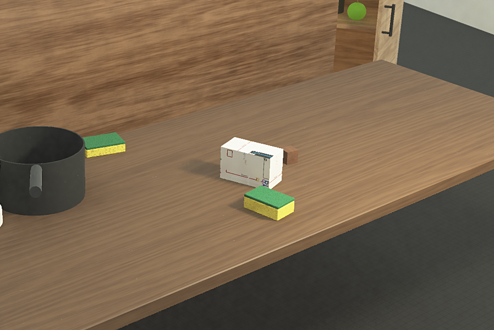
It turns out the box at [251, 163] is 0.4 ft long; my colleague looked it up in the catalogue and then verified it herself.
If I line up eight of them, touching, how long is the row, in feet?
3.2
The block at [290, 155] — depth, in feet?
6.5
